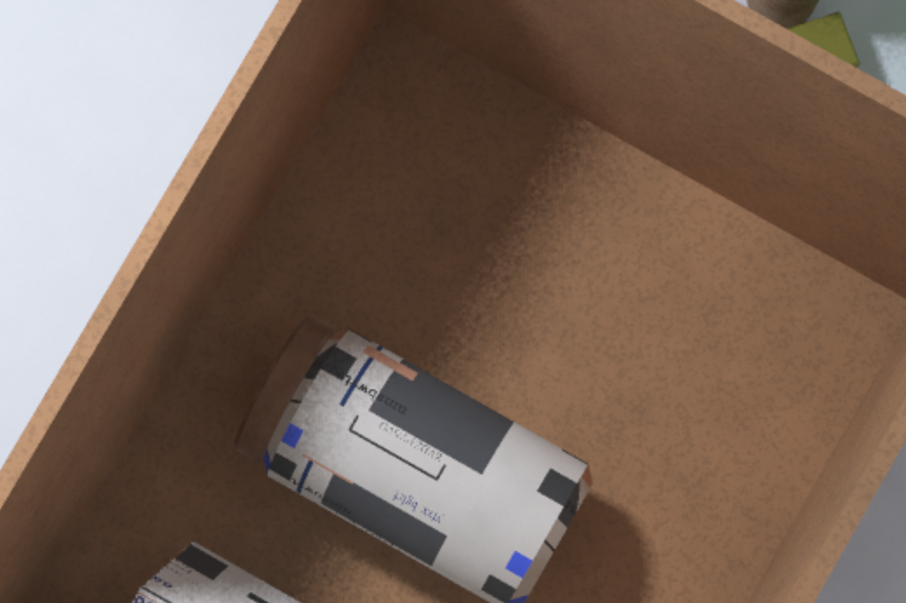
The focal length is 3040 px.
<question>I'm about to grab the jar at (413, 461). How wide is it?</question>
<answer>Approximately 0.07 m</answer>
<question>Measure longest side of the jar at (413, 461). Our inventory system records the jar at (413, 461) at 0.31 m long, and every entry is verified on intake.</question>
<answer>0.31 m</answer>
